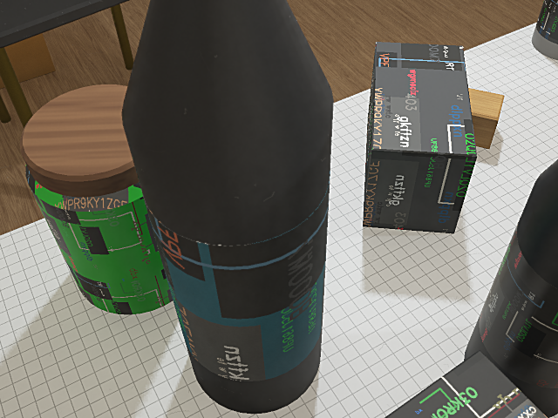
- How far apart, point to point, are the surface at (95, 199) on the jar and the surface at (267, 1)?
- Estimated: 158 millimeters.
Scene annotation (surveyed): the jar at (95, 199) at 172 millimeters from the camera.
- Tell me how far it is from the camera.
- The depth is 172 millimeters.
